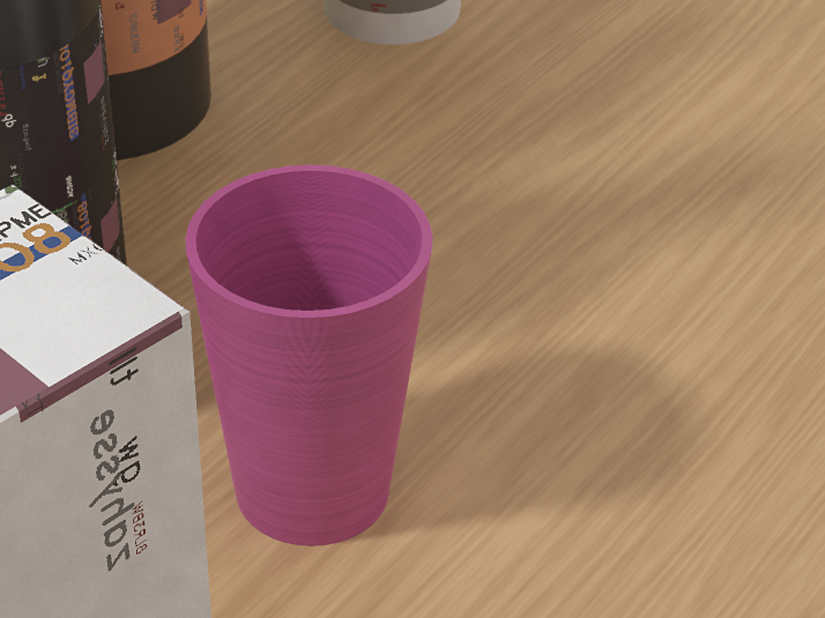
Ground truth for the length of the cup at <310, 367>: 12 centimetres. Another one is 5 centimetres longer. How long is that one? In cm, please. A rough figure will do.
17 centimetres
